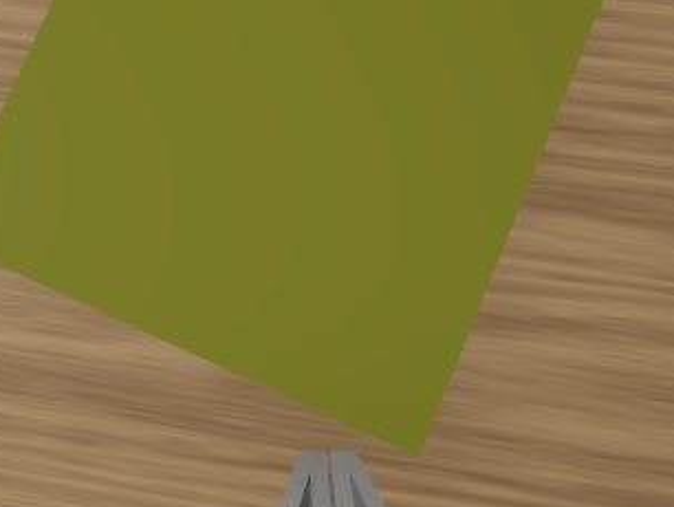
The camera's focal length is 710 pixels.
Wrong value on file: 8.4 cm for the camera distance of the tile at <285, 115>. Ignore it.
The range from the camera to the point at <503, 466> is 15 cm.
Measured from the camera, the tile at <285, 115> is 14.6 cm away.
